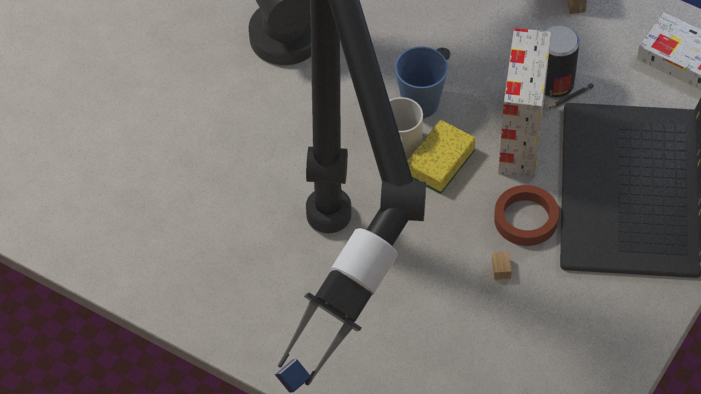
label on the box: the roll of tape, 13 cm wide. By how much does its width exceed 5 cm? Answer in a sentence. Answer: It works out to 8 cm.
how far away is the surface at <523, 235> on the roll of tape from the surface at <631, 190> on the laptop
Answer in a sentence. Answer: It comes to 26 cm.
